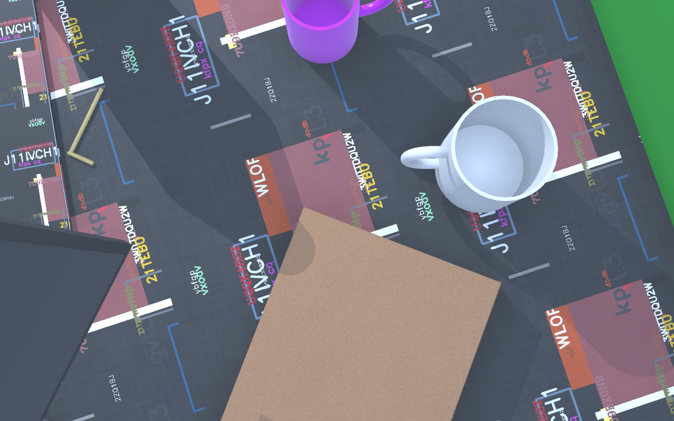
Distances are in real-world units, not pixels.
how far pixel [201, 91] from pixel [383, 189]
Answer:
19.7 cm
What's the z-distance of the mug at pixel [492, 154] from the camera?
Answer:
Estimated at 75.2 cm.
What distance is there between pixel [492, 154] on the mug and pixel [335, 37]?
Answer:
About 18.8 cm apart.
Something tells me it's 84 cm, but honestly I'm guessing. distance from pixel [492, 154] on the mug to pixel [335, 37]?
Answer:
I get 18.8 cm.
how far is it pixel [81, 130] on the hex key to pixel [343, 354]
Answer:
32.5 cm or so.
